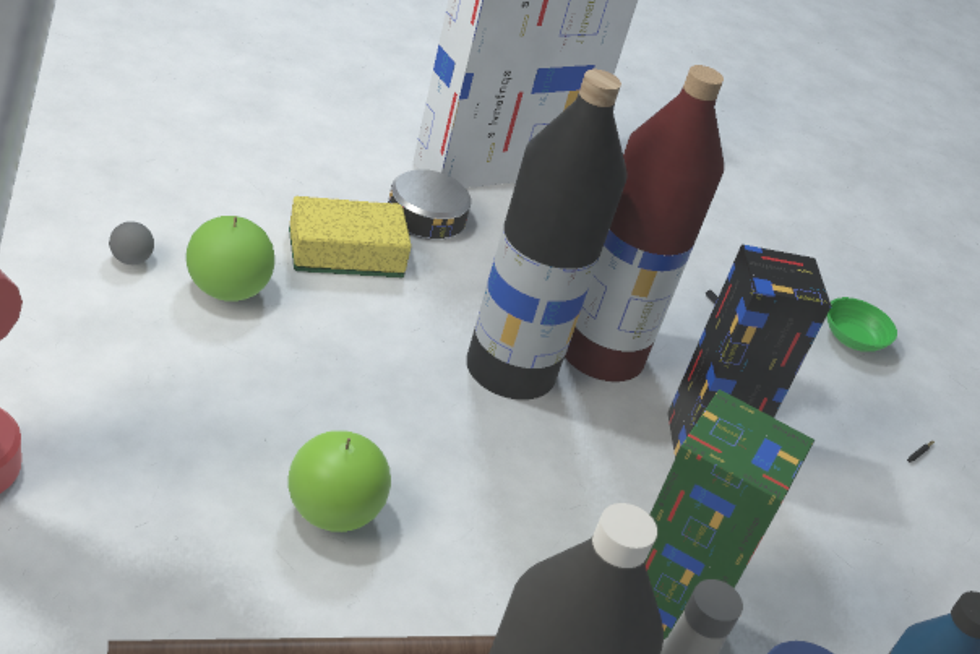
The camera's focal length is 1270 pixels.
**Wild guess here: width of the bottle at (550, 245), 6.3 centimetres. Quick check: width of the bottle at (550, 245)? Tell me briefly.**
About 8.3 centimetres.

